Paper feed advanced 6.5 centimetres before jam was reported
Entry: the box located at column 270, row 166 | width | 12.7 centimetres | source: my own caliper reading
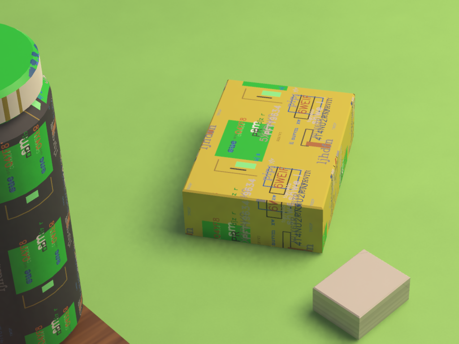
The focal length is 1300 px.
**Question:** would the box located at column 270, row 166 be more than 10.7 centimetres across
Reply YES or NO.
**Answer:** YES

